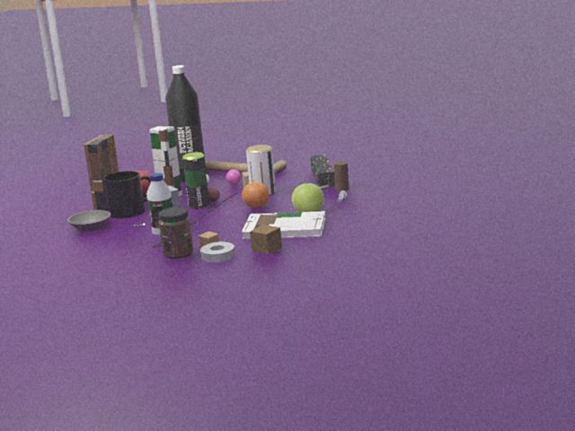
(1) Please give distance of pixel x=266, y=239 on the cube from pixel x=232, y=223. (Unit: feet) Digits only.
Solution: 0.8
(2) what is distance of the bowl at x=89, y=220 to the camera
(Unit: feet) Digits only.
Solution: 7.6
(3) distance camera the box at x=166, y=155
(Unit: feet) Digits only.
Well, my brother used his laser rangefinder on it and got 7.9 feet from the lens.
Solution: 7.9
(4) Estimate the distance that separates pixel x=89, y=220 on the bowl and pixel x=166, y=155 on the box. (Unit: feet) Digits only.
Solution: 0.8
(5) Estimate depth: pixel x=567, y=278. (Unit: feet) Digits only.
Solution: 5.8
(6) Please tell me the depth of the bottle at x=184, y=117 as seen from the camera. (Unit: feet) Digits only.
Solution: 8.3
